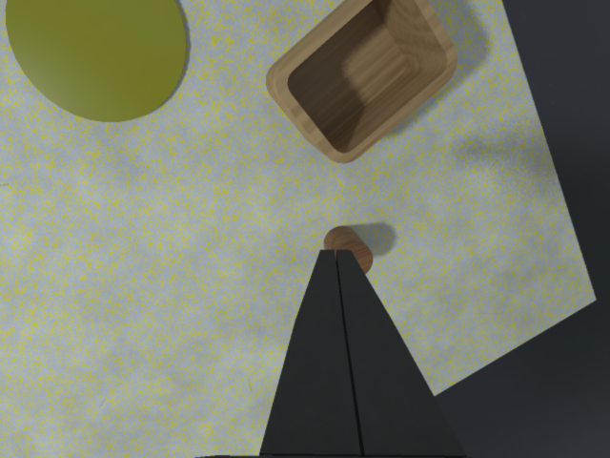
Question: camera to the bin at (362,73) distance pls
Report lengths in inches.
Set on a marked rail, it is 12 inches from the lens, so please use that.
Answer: 12 inches

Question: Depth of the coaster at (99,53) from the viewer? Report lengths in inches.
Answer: approx. 11 inches

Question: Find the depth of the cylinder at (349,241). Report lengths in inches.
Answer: approx. 12 inches

